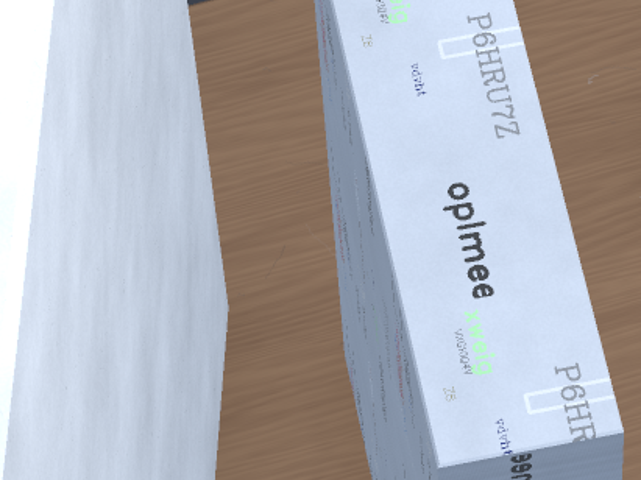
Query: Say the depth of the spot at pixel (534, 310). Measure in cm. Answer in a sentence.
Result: The camera is 117.1 cm from the spot at pixel (534, 310).
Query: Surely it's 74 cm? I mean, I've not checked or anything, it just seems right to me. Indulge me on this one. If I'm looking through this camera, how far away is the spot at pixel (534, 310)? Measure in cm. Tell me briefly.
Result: Looks like 117.1 cm.
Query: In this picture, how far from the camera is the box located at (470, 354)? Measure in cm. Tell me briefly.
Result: Around 116.4 cm.
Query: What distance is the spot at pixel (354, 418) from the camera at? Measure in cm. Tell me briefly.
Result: Maybe 149.4 cm.
